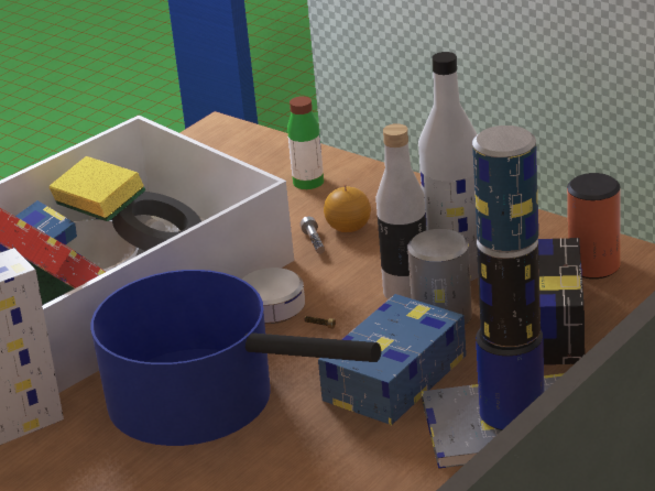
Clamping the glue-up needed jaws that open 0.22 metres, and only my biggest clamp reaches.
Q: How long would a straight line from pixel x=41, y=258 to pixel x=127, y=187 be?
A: 0.22 metres
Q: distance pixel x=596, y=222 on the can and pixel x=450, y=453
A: 0.42 metres
